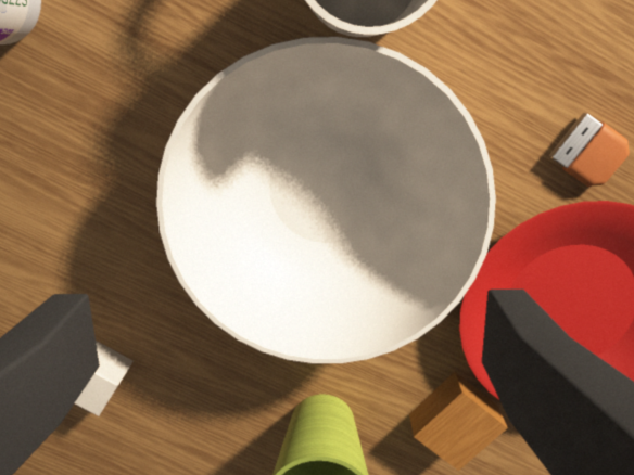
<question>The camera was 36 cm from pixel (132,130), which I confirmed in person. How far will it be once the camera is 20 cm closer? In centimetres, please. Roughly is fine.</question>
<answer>16 cm</answer>
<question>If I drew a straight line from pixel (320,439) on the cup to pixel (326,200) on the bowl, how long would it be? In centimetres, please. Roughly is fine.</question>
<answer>~15 cm</answer>
